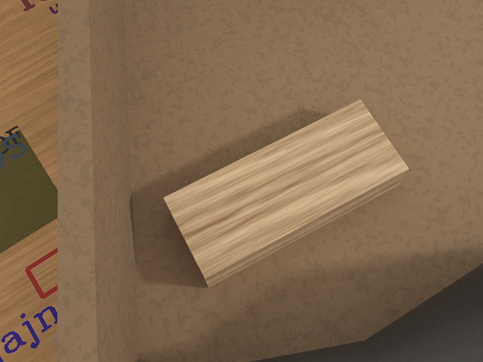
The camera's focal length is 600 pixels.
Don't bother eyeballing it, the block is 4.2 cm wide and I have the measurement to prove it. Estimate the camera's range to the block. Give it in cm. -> About 25.3 cm.
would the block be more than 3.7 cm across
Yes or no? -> Yes.
